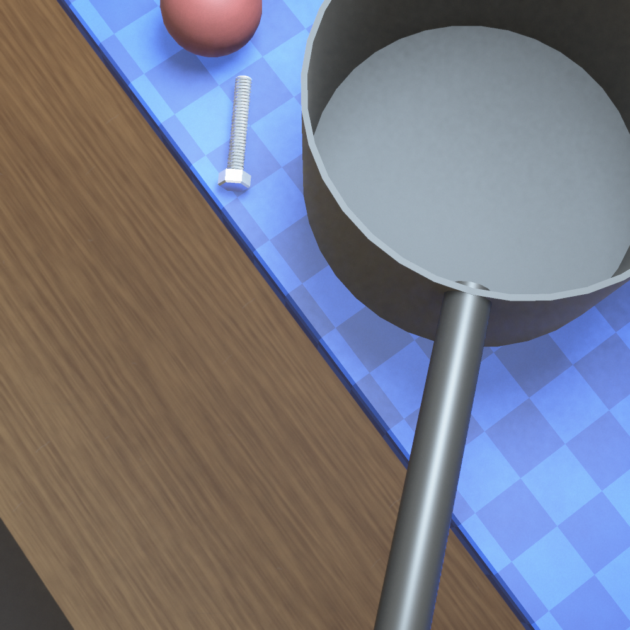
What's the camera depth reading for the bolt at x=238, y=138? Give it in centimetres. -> 59 centimeters.
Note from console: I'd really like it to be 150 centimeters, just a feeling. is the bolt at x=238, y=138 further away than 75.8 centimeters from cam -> Nope.
